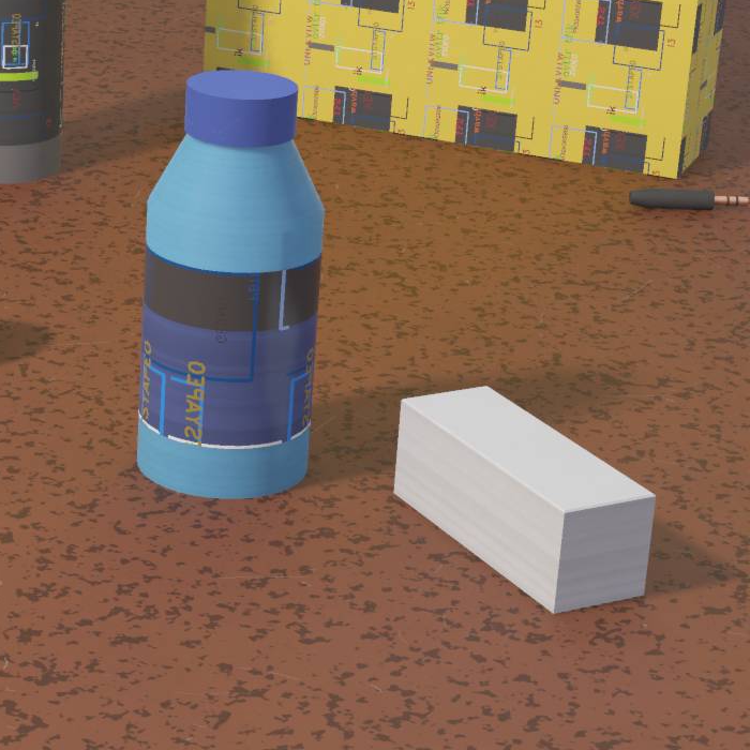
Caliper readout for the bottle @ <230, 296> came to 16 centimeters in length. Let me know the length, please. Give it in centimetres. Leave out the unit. 16
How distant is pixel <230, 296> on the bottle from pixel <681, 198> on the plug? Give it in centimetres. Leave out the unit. 46.2
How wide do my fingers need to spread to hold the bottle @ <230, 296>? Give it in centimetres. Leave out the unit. 6.5
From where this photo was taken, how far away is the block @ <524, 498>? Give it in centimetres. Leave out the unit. 87.4
